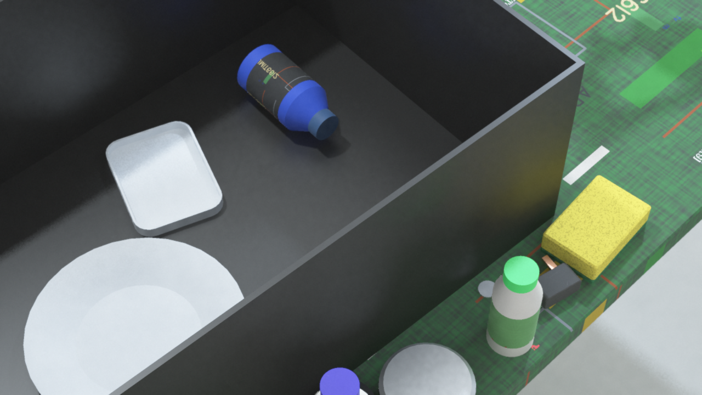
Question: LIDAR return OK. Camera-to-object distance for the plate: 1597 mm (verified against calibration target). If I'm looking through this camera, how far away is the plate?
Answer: 1597 mm

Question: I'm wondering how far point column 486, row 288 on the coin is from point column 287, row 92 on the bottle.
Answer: about 387 mm

